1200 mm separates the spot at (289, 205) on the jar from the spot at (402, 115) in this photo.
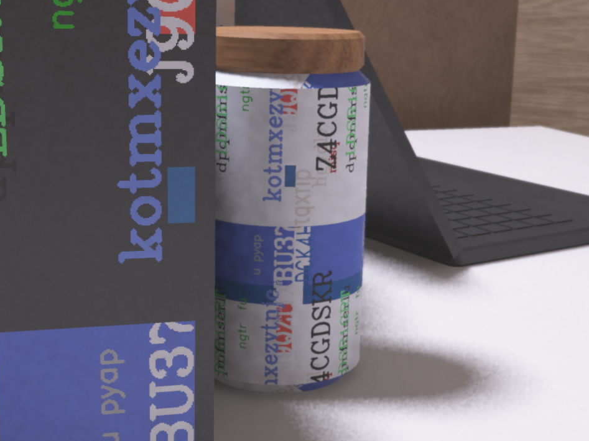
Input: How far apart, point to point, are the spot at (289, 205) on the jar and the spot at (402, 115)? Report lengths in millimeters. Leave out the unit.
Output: 1200
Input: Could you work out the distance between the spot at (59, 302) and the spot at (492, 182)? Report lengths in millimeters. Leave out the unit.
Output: 772
